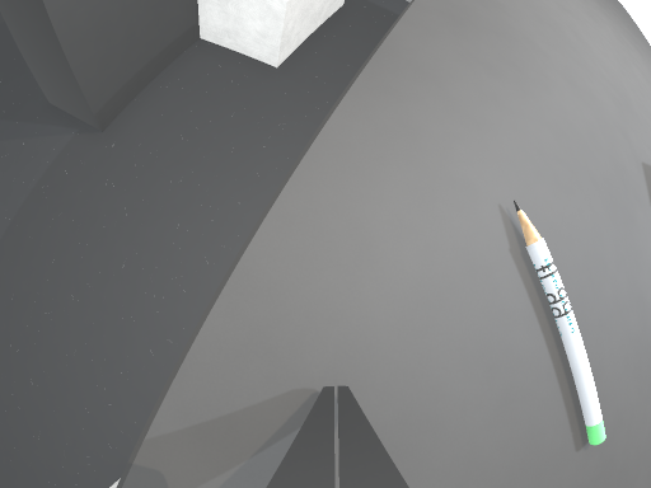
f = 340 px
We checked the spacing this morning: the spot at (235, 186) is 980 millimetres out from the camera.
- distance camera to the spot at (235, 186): 980 millimetres
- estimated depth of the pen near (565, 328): 115 millimetres
